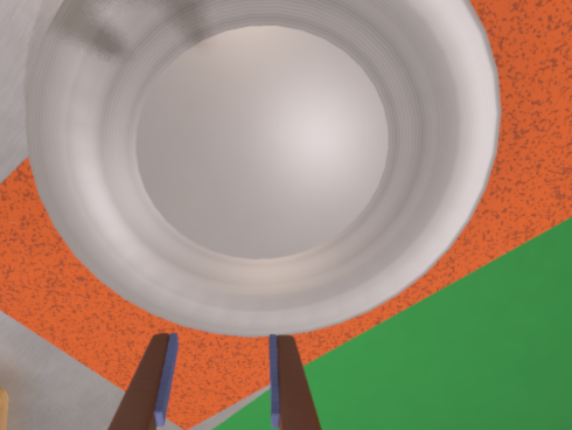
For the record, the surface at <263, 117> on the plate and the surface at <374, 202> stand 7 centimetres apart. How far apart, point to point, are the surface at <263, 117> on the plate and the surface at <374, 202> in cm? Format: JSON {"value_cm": 7}
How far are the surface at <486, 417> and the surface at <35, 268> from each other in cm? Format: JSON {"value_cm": 146.8}
